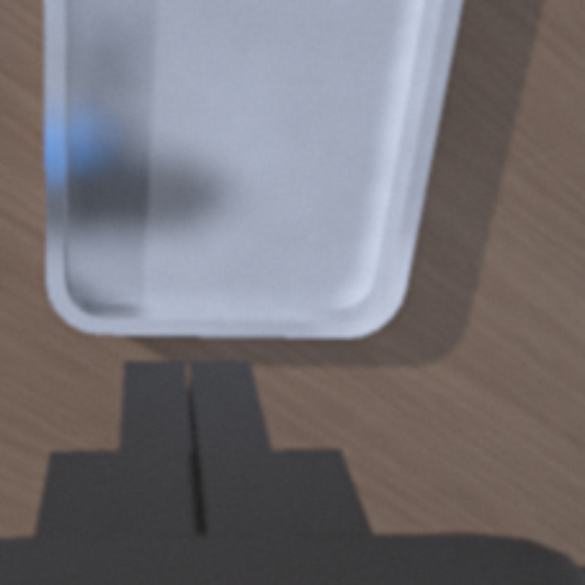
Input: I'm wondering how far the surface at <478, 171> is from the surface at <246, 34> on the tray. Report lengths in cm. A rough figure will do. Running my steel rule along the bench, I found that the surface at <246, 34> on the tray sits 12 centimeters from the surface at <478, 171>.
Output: 12 centimeters
